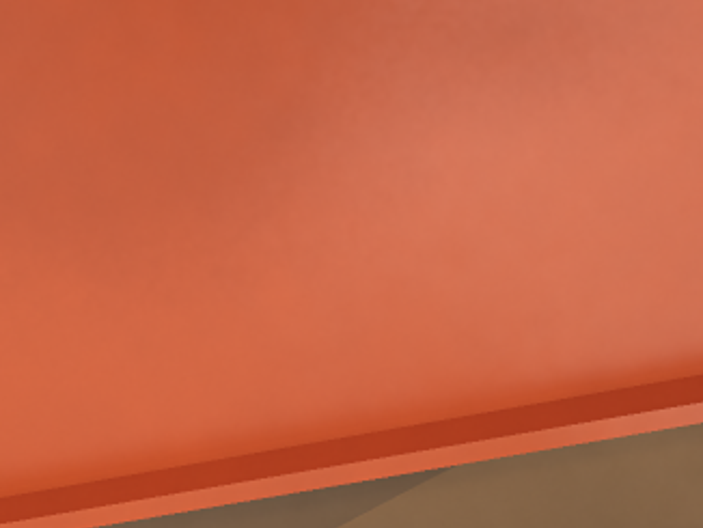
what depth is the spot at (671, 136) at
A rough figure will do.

20 centimetres

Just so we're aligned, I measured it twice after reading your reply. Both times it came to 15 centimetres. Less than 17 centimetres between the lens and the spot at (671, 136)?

Yes

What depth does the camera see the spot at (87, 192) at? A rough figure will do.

14 centimetres

